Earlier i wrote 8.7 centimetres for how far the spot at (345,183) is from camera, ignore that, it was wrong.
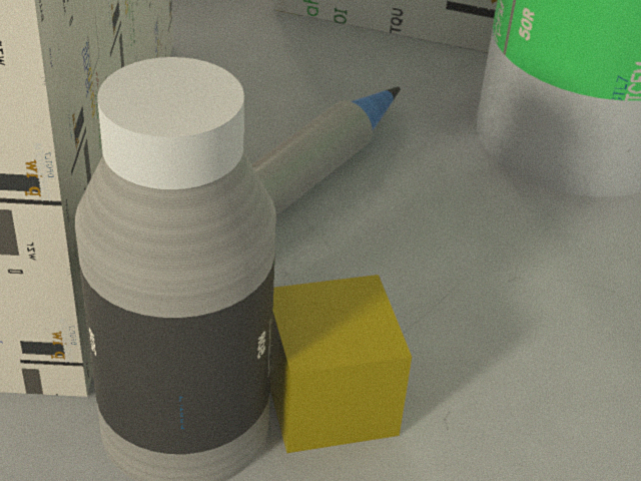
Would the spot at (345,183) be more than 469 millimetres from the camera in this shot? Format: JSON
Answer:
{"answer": false}
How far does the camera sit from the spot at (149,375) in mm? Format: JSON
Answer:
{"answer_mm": 243}
